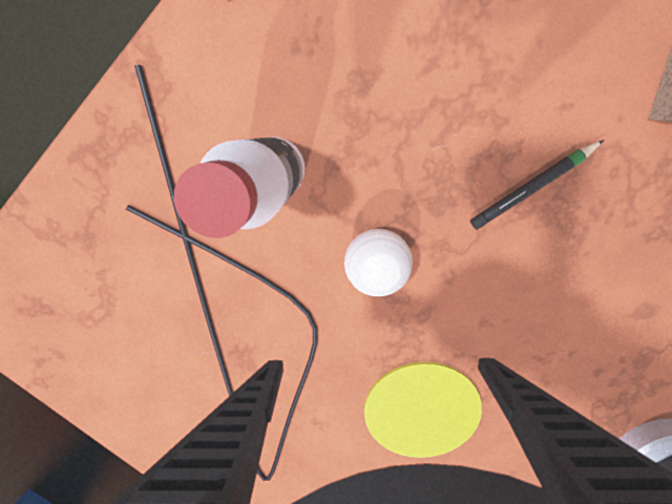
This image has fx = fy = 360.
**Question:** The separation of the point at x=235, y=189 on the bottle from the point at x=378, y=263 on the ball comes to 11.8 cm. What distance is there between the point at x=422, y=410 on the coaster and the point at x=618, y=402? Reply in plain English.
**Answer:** 17.1 cm

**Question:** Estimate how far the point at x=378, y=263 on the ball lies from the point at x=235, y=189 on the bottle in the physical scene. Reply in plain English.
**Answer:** It comes to 11.8 cm.

